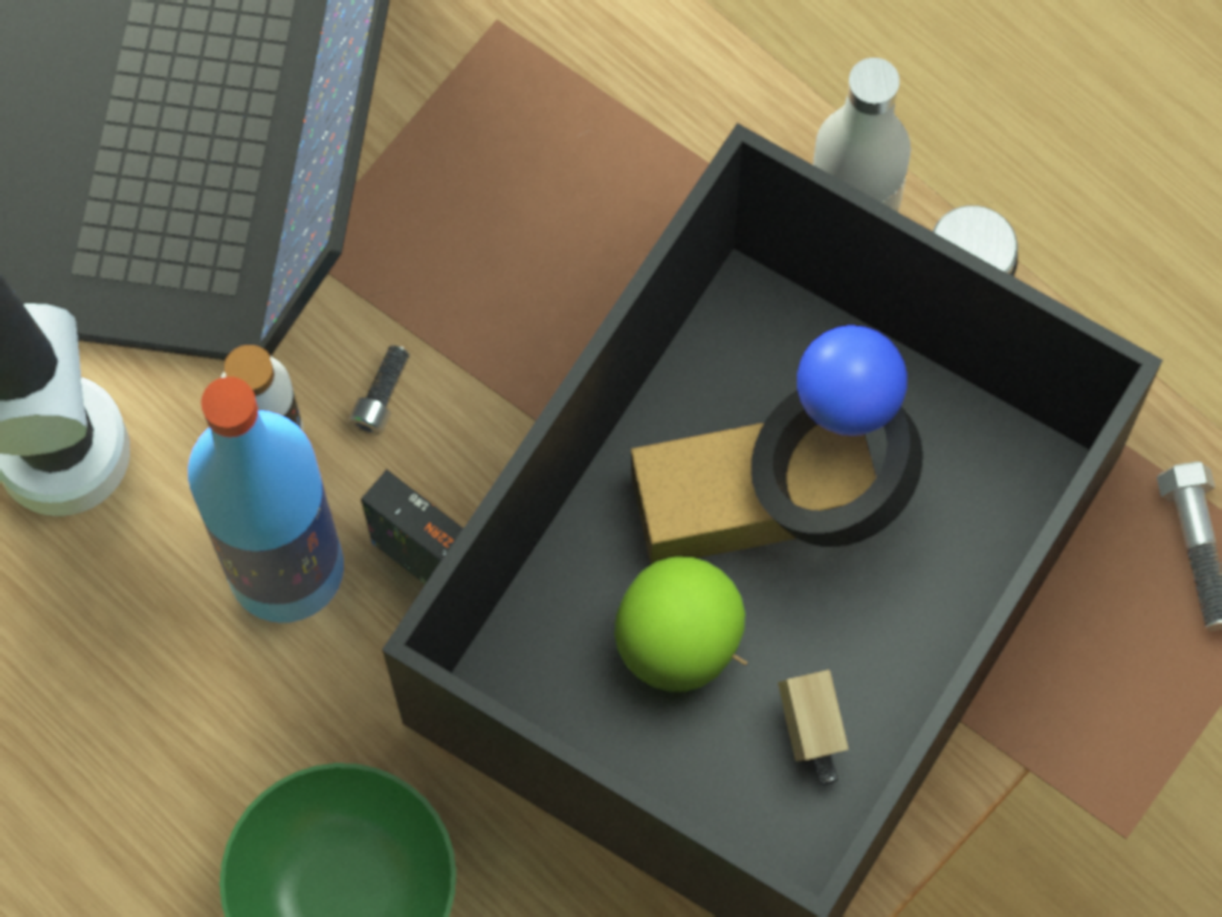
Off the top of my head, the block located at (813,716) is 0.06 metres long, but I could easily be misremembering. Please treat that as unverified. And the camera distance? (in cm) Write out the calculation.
Actual size ≈ 5.0 cm
Edges: (803, 675), (821, 754)
Size in pixels = √((821 - 803)² + (754 - 675)²) = 81 px
Focal length ≈ 3060 px
Distance = focal length · actual size / size in pixels = 3060 · 5.0 / 81 = 188.9 cm
